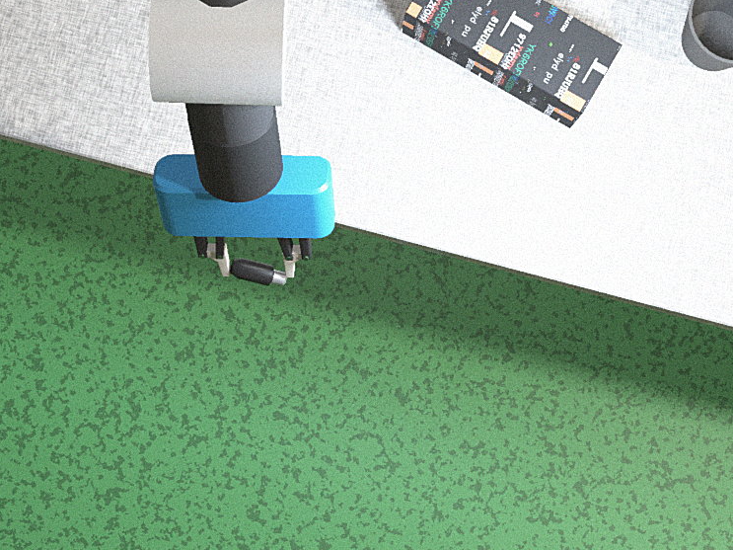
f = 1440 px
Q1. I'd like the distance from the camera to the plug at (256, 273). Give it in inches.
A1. ~49.5 inches.

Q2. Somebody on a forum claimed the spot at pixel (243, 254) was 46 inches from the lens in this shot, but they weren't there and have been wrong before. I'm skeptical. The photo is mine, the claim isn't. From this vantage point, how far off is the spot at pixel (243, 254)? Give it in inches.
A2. ~89.6 inches.

